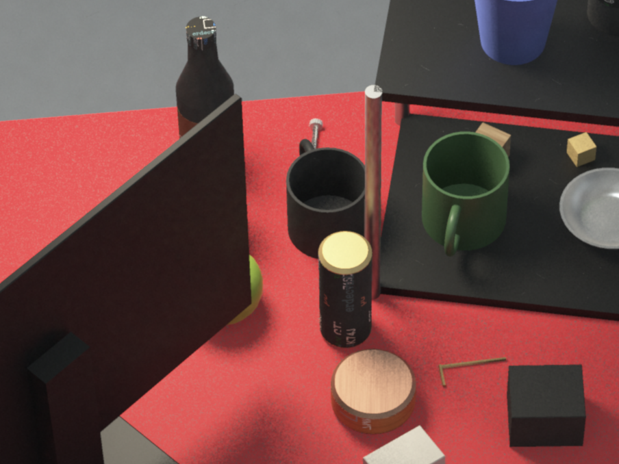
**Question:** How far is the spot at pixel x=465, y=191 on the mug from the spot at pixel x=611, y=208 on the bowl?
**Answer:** 0.5 ft

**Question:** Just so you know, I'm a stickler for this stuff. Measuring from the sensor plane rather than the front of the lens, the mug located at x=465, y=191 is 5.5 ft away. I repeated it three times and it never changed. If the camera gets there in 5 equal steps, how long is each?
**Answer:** 1.1 ft

